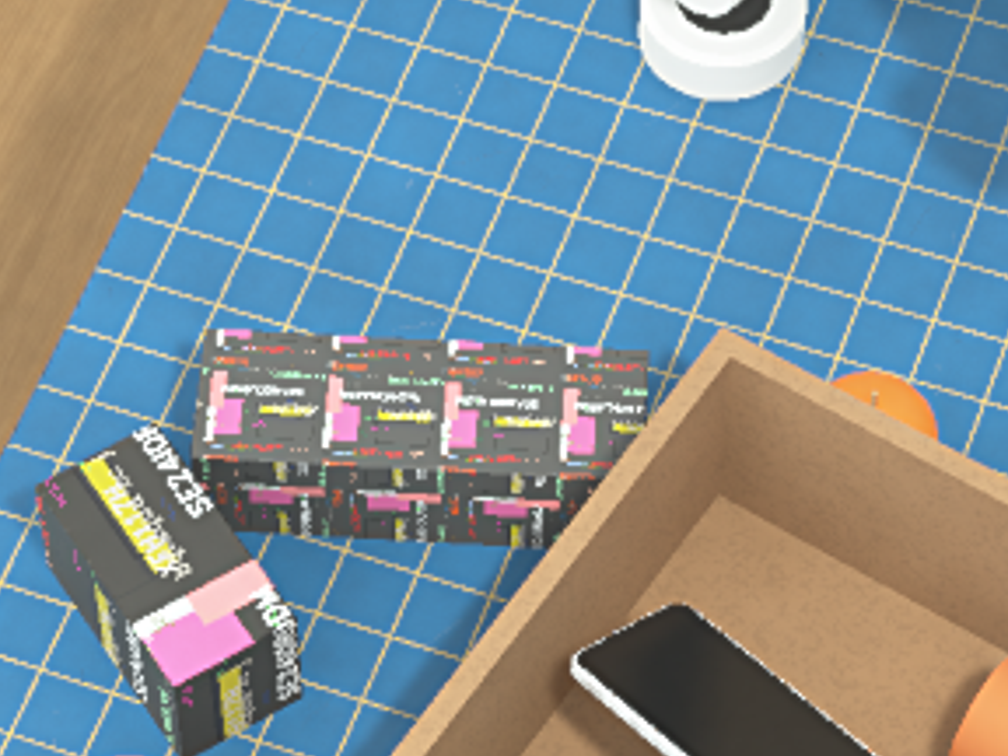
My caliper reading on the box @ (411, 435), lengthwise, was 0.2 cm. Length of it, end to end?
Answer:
About 0.2 meters, going by the photo. Is 0.2 cm a typo?
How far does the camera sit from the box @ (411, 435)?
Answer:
2.04 meters
